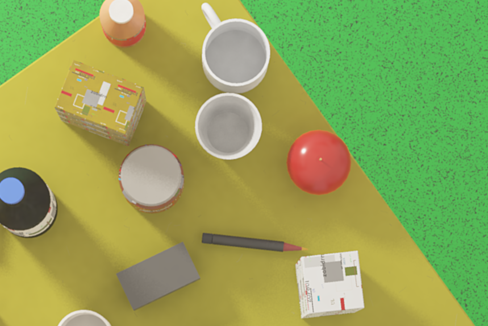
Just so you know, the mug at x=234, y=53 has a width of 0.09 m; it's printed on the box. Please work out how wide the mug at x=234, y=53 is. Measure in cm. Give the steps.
Actual size = 9.0 cm (from the question)
There's nothing to calculate: the width is 9.0 cm.
